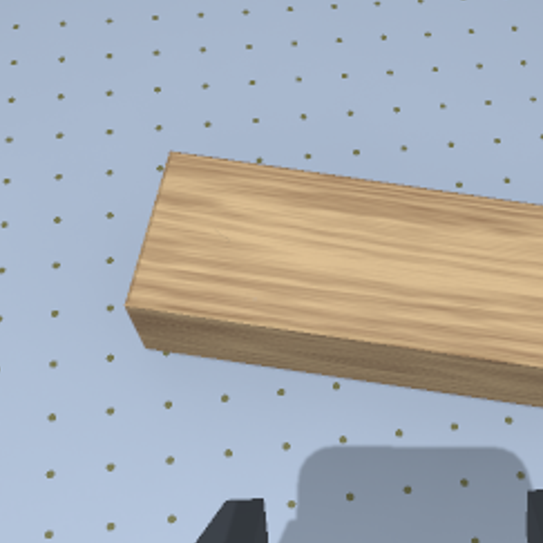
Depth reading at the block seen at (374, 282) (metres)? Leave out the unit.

0.168

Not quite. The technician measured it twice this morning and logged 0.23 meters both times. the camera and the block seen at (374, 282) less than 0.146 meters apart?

No

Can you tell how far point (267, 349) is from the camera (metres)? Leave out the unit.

0.242

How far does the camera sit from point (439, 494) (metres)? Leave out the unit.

0.237

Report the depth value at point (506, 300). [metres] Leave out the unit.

0.226

